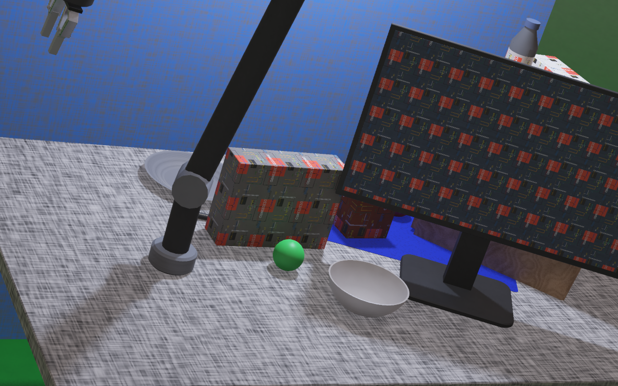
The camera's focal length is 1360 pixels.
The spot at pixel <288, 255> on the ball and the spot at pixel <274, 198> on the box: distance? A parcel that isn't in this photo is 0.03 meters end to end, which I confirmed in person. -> I get 0.11 meters.
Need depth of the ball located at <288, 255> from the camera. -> It's 2.4 meters away.
